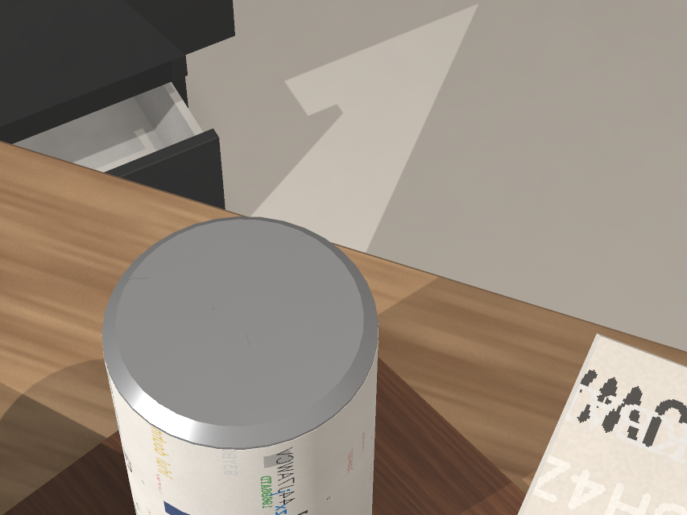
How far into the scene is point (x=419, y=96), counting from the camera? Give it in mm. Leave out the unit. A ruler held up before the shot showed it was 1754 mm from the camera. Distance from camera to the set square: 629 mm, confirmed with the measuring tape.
1754
